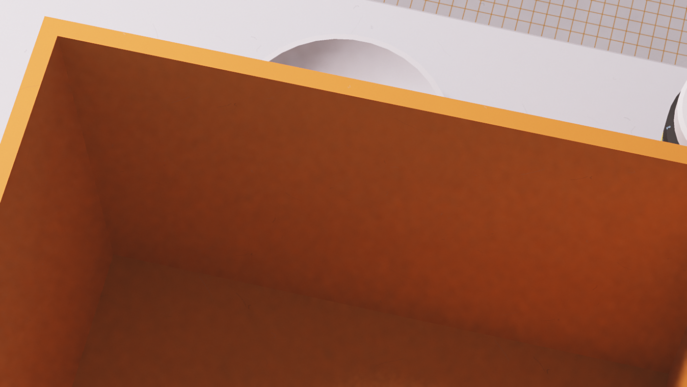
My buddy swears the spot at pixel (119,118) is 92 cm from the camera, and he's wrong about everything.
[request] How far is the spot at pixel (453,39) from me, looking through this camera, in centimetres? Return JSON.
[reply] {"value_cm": 110.1}
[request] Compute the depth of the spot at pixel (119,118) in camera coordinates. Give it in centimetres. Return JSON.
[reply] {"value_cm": 90.3}
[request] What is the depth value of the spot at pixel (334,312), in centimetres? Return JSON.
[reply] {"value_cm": 102.8}
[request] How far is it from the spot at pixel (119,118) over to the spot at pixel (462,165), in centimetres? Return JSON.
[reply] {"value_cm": 15.4}
